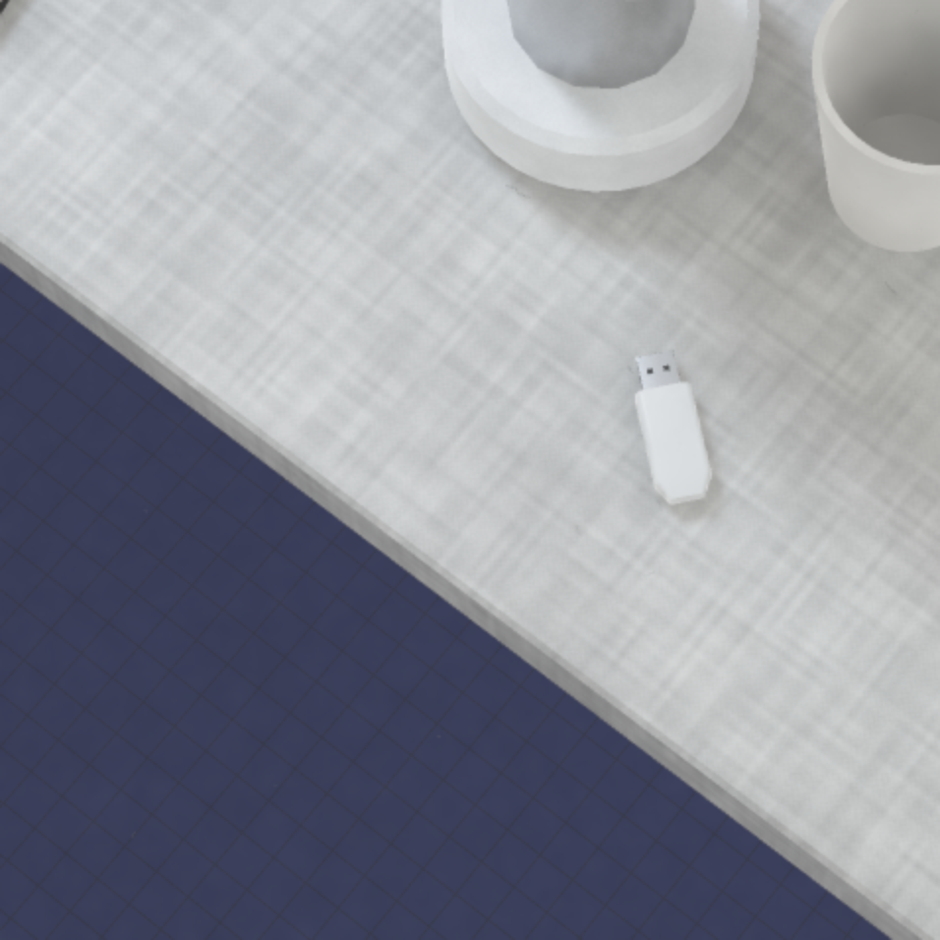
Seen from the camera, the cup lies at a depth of 1039 mm.
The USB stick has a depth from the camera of 1001 mm.
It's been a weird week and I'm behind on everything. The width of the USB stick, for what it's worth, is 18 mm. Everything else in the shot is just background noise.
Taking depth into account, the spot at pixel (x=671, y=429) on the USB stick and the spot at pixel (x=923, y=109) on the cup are 139 mm apart.
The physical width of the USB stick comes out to 18 mm.
